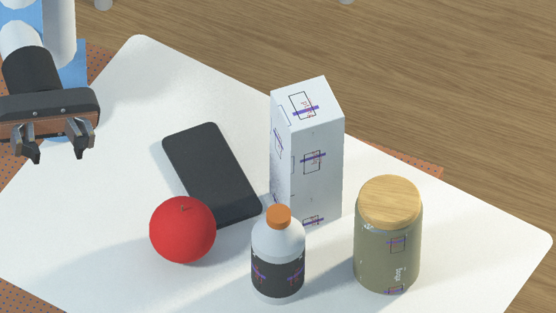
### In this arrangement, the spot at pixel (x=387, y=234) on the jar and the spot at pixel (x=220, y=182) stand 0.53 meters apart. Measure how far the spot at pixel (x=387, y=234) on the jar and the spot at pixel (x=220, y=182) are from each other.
0.53 meters

